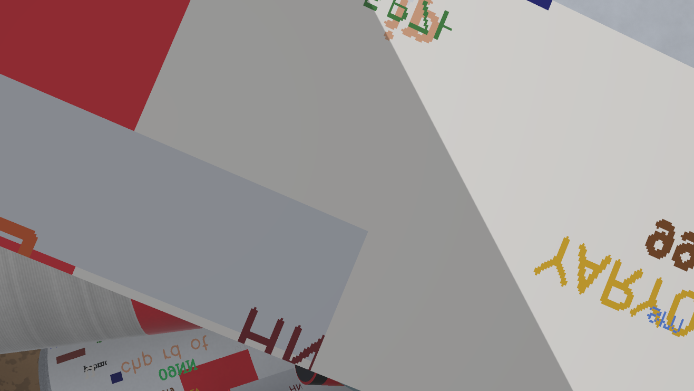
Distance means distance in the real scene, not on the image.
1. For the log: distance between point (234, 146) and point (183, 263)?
18 mm
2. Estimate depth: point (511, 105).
177 mm
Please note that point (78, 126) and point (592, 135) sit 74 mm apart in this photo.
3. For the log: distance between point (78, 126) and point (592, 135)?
74 mm
